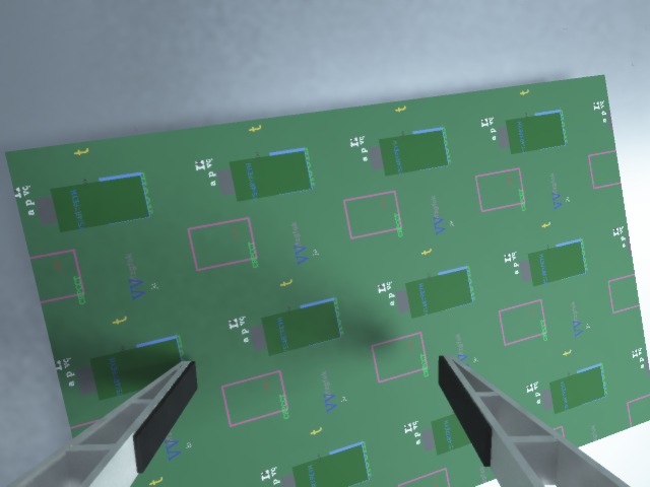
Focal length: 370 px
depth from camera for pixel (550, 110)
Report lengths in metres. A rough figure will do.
Approximately 0.16 m.
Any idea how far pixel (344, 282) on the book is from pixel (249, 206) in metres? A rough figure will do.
Approximately 0.05 m.
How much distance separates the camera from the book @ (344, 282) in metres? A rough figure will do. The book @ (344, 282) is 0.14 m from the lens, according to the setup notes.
0.14 m.
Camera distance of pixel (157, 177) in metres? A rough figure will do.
Approximately 0.13 m.
